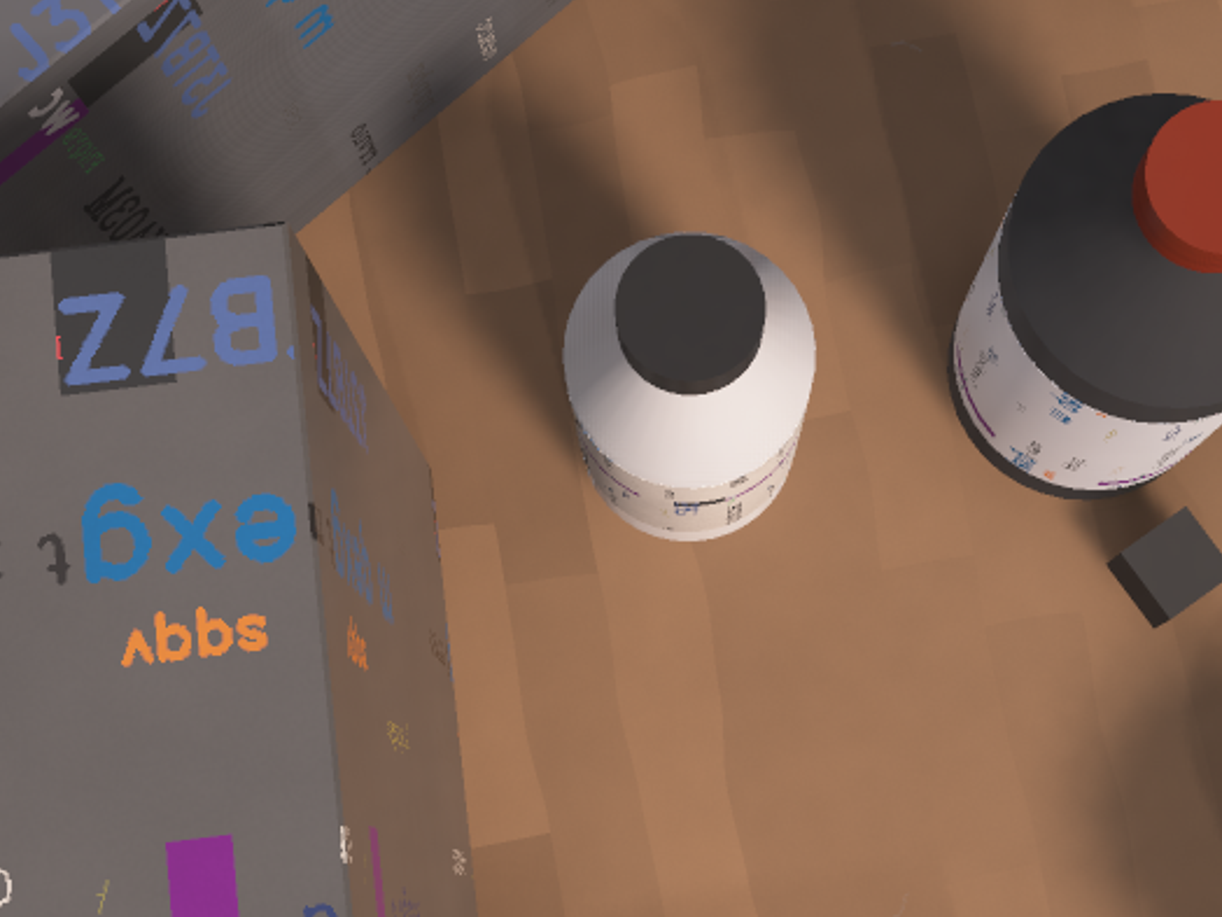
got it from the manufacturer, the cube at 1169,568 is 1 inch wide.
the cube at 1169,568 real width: 1 inch.
